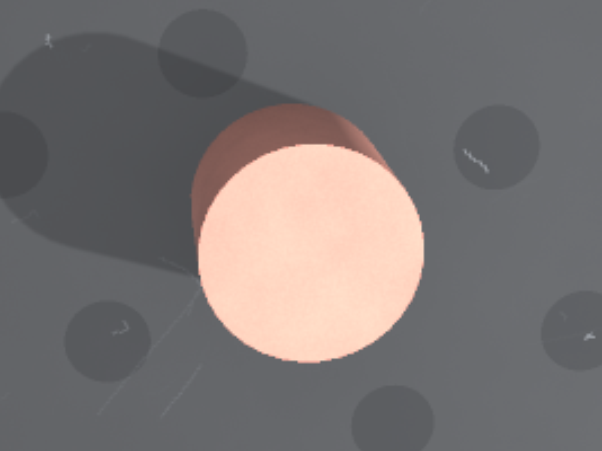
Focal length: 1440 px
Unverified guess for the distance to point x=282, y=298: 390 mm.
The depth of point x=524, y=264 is 405 mm.
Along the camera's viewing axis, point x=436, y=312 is 406 mm out.
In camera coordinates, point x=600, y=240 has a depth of 405 mm.
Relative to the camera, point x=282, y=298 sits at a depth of 348 mm.
